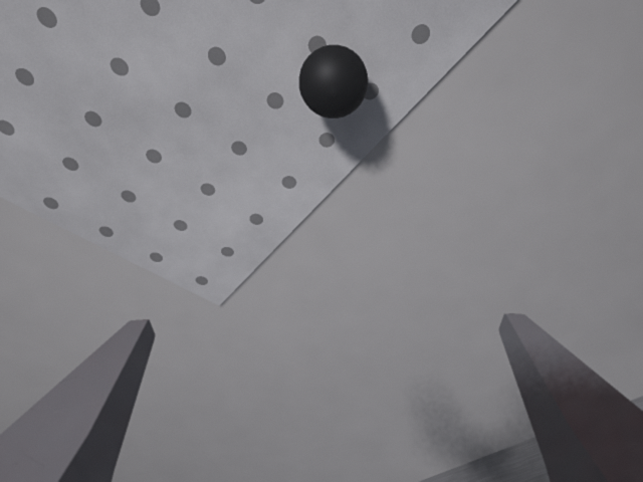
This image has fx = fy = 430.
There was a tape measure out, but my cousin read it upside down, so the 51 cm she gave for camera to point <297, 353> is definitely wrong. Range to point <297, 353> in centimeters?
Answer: The z-distance from the camera to point <297, 353> is 43.9 cm.
